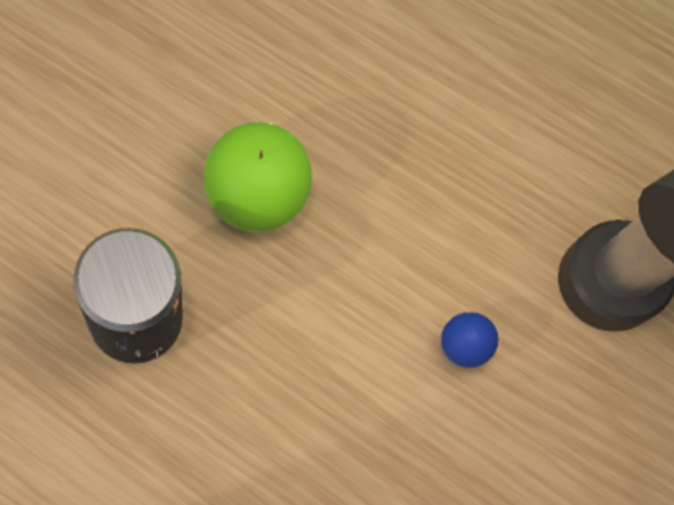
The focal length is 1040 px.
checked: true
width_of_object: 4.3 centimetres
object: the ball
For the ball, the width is 4.3 centimetres.
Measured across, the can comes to 7.4 centimetres.
